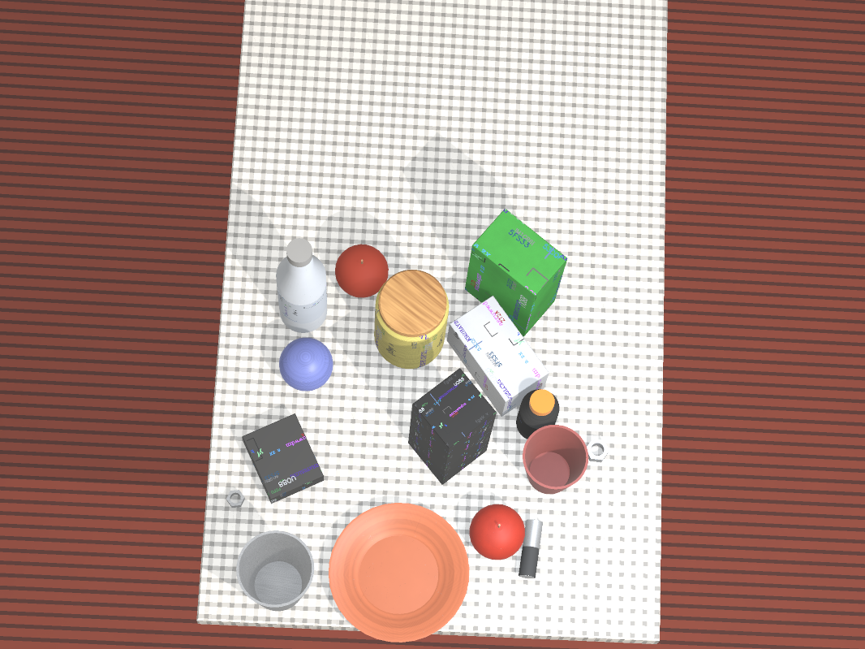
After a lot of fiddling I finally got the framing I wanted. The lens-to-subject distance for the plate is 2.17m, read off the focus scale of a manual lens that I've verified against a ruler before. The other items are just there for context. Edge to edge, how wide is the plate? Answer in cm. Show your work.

Distance from the camera = 217.0 cm (from the question)
Opposite edges: (336, 604), (461, 541)
Span in pixels = sqrt((461 - 336)**2 + (604 - 541)**2) = 140 px
Focal length ~ 2100 px
Physical span = distance from the camera * span in pixels / focal length = 217.0 * 140 / 2100 = 14.5 cm
